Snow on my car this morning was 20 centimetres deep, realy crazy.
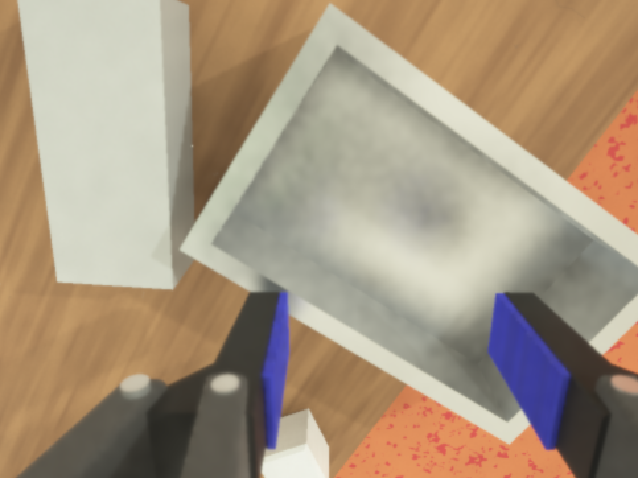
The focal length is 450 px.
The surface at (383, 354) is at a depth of 13.2 centimetres.
